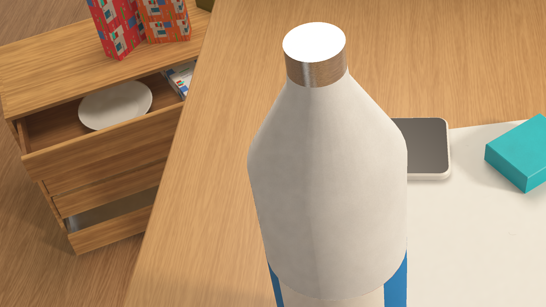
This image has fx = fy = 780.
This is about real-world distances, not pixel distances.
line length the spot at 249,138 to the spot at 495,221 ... 0.25 metres
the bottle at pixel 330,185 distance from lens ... 0.39 metres
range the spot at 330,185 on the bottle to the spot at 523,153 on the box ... 0.35 metres
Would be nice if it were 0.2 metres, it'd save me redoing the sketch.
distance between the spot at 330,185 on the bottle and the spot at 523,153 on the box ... 0.35 metres
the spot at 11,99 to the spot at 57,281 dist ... 0.45 metres
